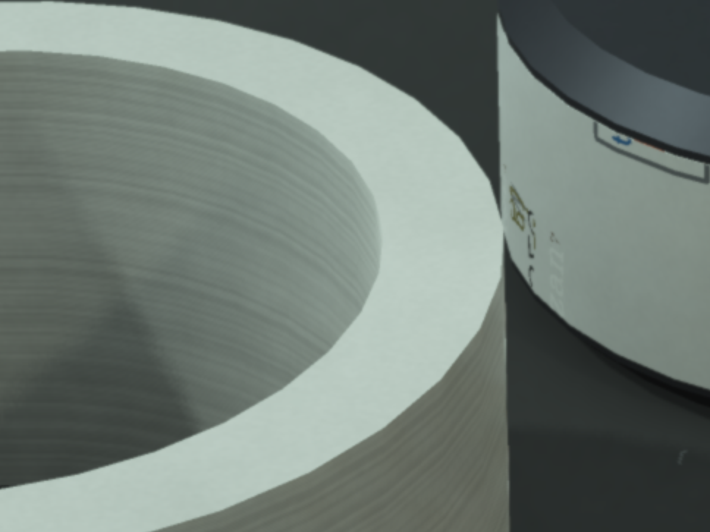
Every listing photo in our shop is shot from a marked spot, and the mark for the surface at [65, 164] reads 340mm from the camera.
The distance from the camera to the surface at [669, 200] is 351mm.
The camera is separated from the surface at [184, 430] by 349mm.
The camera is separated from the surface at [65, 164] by 340mm.
